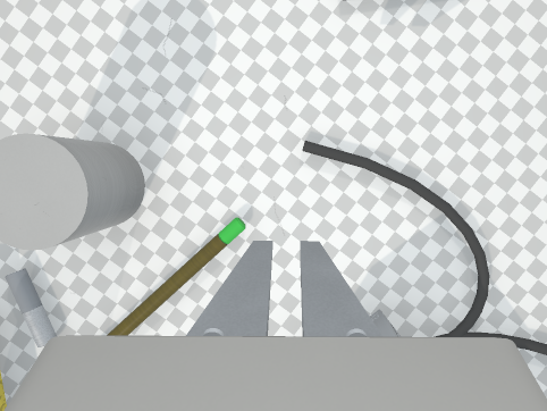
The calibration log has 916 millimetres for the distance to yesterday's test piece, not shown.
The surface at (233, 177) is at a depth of 241 millimetres.
